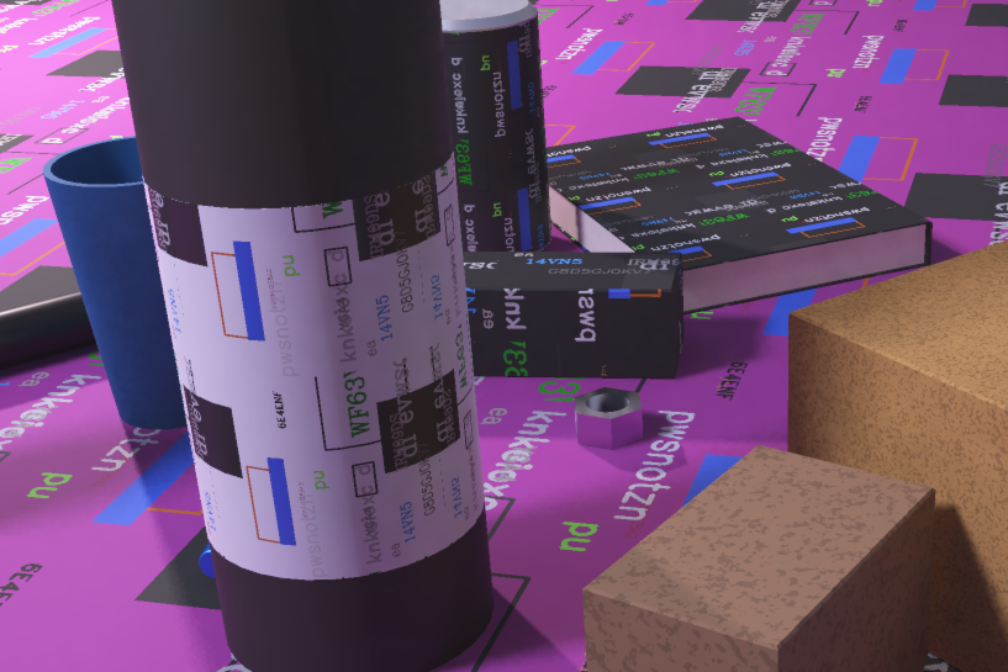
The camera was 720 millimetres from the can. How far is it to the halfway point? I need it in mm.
That comes to 360 millimetres.

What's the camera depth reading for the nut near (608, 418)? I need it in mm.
The depth is 586 millimetres.

